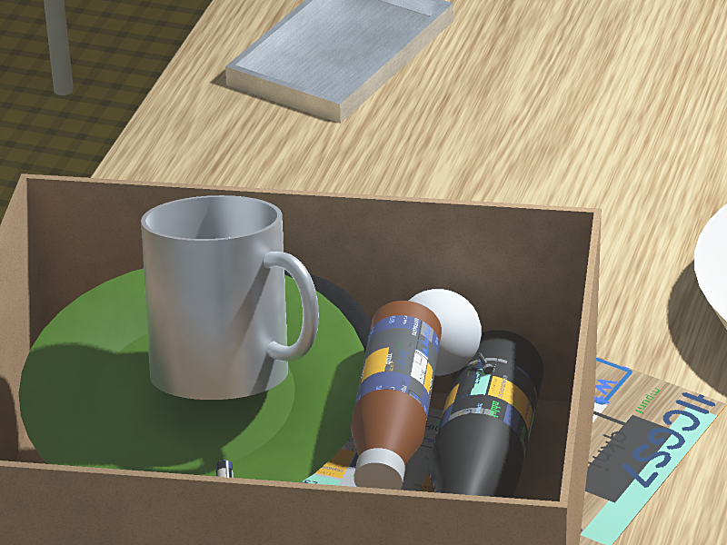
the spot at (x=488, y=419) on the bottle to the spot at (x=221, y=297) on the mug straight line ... 20 centimetres.
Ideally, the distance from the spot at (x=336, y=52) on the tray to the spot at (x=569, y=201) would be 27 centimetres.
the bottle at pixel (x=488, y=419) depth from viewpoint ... 176 centimetres.
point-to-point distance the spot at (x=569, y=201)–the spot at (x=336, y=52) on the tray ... 29 centimetres.
